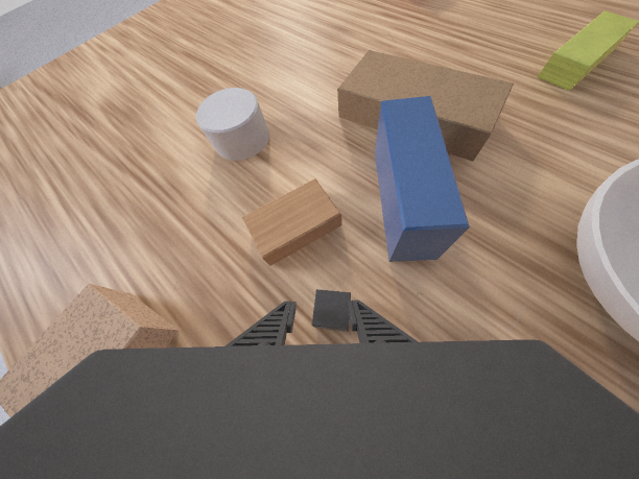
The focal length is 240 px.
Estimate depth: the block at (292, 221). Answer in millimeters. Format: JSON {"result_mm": 159}
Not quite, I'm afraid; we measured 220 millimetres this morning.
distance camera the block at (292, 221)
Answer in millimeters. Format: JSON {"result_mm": 220}
